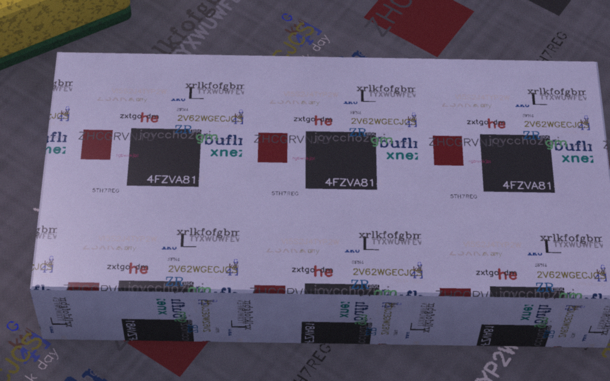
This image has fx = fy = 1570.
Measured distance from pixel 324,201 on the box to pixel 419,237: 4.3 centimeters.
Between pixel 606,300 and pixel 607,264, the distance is 1.6 centimeters.
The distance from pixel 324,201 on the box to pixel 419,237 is 4.3 centimeters.
